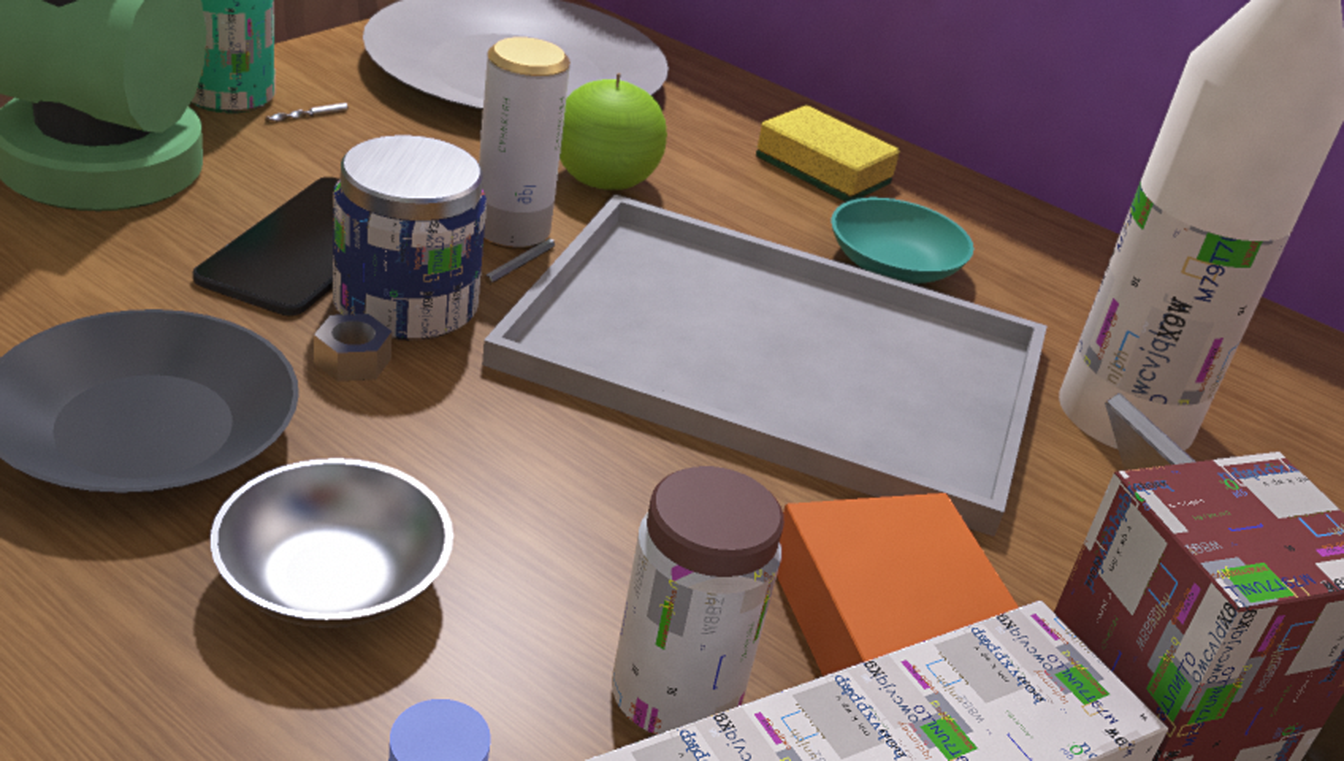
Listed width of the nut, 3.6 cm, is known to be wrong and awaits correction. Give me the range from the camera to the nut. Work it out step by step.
True span ≈ 4.3 cm
Opposite edges: (314, 347), (390, 347)
Span in the image = 390 − 314 = 76 px
Focal length ≈ 1380 px
Distance = focal length × true span ÷ span in the image = 1380 × 4.3 ÷ 76 = 78.1 cm
